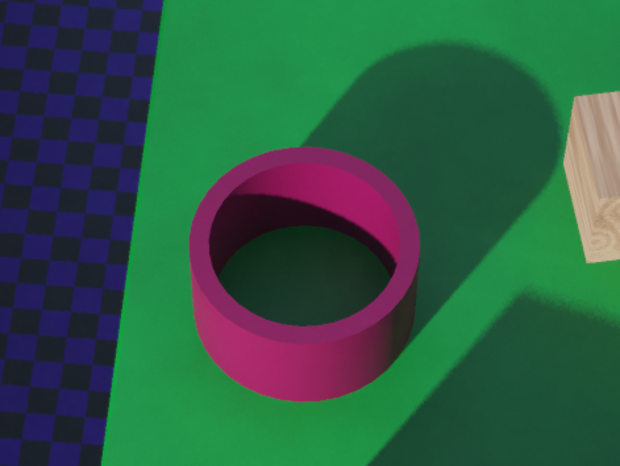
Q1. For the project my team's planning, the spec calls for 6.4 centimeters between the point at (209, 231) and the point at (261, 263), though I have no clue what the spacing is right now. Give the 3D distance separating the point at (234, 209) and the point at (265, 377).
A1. Straight line: 7.1 centimeters.

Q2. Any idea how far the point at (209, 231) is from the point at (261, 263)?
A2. I'd say 5.4 centimeters.

